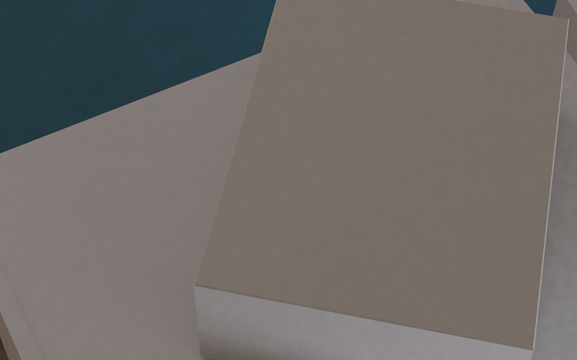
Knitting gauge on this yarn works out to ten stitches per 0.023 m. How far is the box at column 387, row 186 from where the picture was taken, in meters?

0.655 meters or so.

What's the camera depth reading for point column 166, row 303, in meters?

Maybe 0.704 meters.

